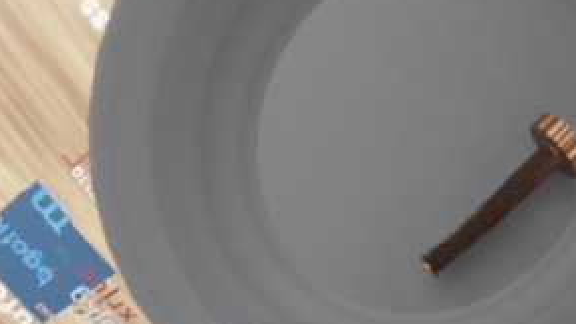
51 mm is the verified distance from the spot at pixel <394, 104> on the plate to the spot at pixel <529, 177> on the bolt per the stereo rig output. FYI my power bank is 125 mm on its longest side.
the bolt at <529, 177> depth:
143 mm
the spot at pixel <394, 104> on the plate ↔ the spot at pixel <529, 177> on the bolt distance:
51 mm
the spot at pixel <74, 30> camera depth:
141 mm
